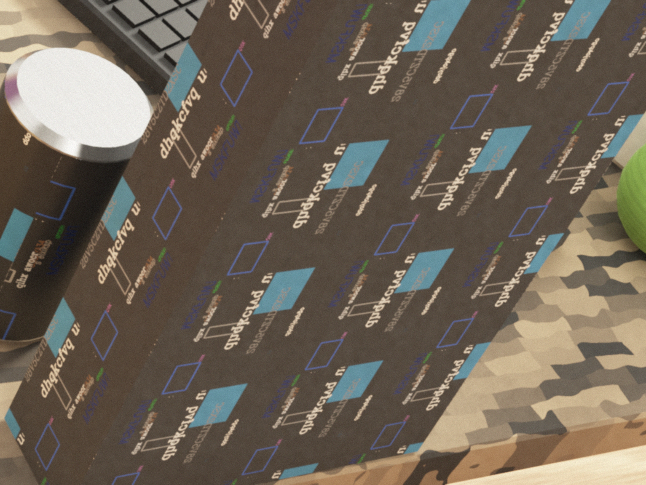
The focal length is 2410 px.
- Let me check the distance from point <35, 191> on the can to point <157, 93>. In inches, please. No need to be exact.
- About 9 inches, straight-line.
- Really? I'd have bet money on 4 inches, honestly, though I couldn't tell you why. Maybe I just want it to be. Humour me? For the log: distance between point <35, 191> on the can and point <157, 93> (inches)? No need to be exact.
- About 9 inches.
